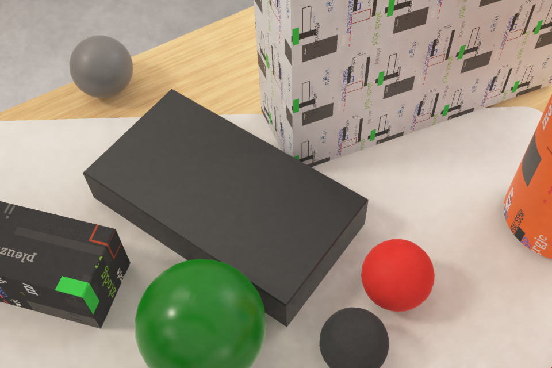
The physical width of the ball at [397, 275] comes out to 3.9 cm.
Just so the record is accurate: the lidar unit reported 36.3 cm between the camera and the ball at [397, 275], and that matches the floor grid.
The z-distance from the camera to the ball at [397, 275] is 36.3 cm.
